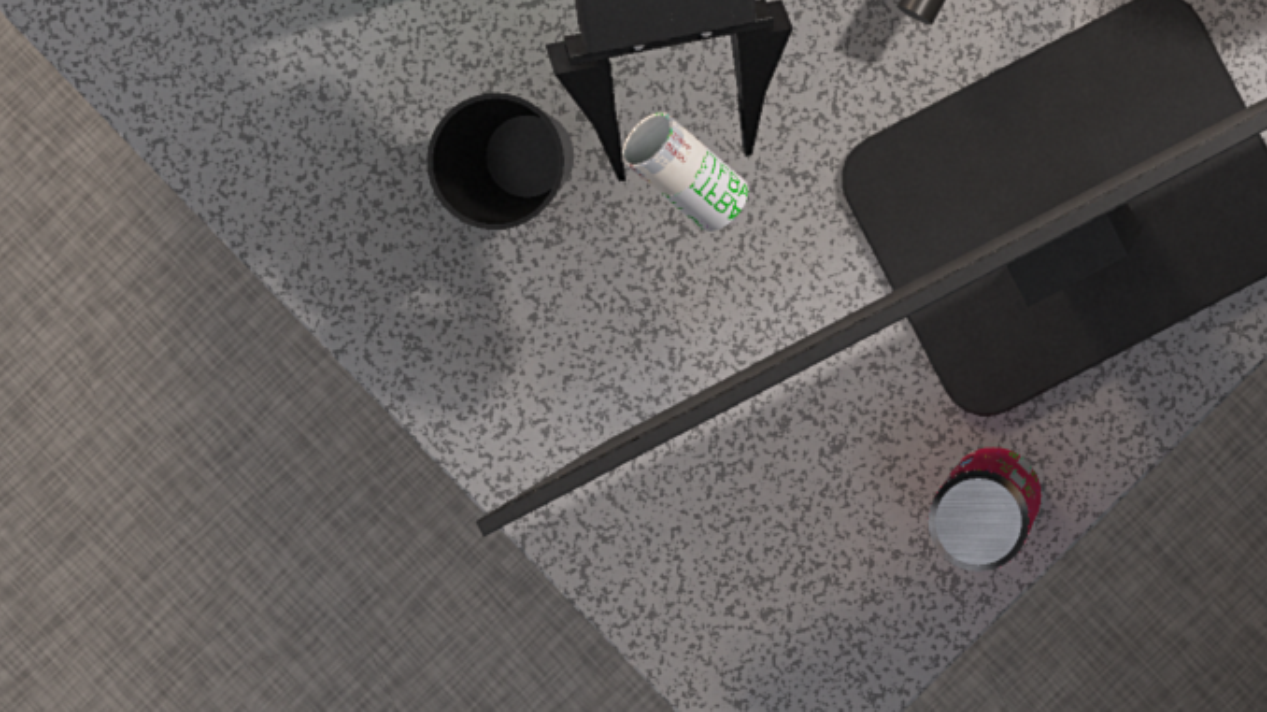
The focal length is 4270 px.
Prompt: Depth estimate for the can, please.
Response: 2.23m

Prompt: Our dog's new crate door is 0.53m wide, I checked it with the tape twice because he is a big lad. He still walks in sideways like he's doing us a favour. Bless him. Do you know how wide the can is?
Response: 0.05m

